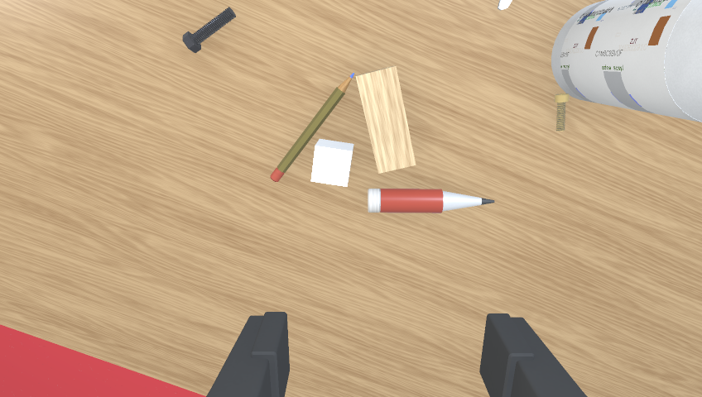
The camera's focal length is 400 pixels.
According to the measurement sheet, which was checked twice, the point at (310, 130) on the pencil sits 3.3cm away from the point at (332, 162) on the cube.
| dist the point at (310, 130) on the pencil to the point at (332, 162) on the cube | 3.3cm. |
